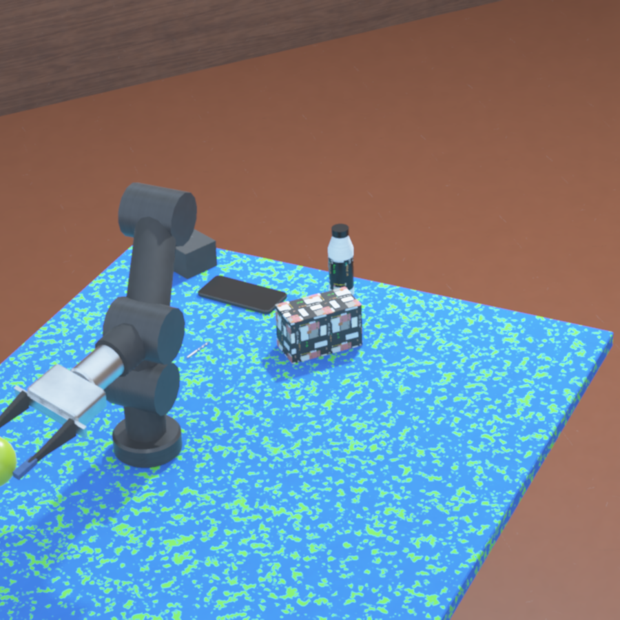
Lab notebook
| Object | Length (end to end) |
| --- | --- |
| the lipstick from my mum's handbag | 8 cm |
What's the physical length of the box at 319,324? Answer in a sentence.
The overall length of the box at 319,324 works out to 15 cm.

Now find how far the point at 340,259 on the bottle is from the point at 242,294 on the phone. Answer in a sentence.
The point at 242,294 on the phone and the point at 340,259 on the bottle are 19 cm apart.

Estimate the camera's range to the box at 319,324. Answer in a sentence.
The box at 319,324 sits 276 cm from the camera.

